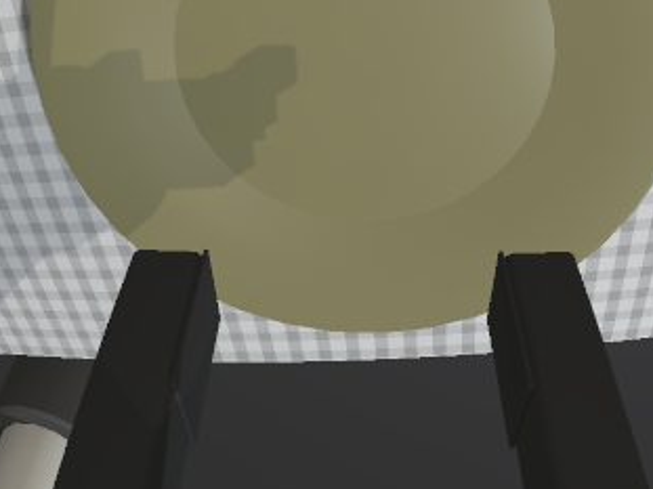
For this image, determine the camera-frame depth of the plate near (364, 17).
25 centimeters

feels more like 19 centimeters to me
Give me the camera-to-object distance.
25 centimeters

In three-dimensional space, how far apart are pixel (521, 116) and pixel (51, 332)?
28.9 centimeters

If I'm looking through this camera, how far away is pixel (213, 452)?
178.2 centimeters

